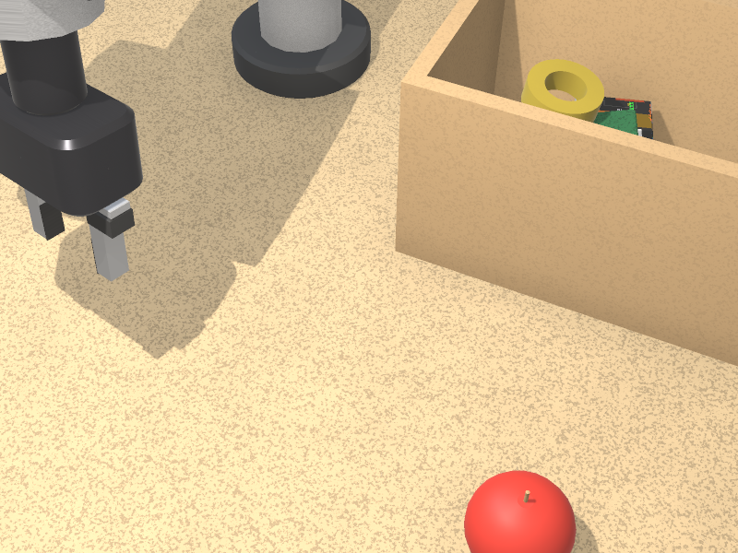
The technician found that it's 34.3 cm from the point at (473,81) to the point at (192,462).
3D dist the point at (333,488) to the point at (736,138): 40.2 cm
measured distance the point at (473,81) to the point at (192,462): 34.3 cm
